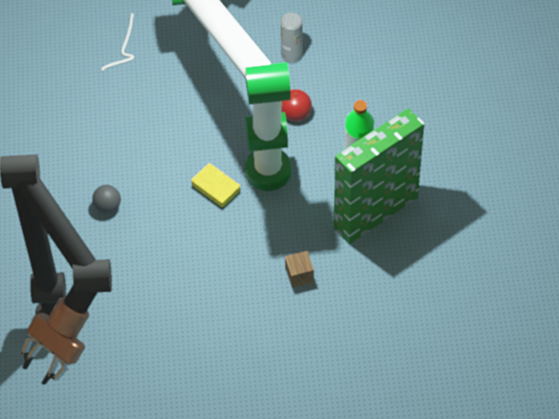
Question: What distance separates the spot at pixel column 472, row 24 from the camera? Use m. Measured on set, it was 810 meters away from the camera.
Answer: 810 meters can't be right. It looks like about 4.35 meters.

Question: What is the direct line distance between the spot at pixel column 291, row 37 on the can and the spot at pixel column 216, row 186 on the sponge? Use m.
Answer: 0.43 meters

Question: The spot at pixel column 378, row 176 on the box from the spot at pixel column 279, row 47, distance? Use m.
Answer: 0.61 meters

